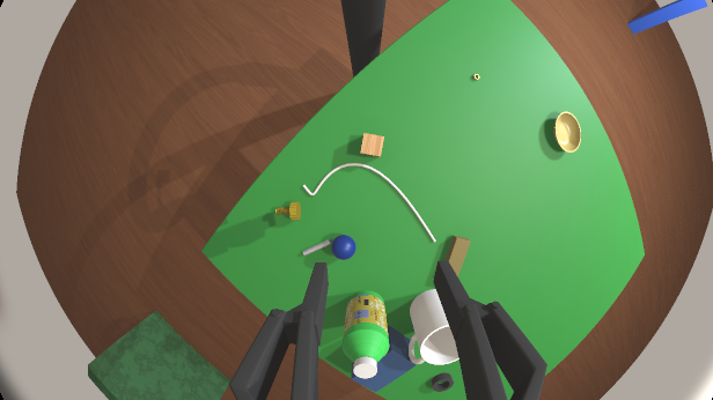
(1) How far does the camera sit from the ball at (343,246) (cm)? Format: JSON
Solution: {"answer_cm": 37.4}
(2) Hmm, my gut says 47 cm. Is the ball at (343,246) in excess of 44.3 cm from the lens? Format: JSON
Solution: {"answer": false}
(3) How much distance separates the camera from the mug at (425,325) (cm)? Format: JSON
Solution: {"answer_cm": 33.9}
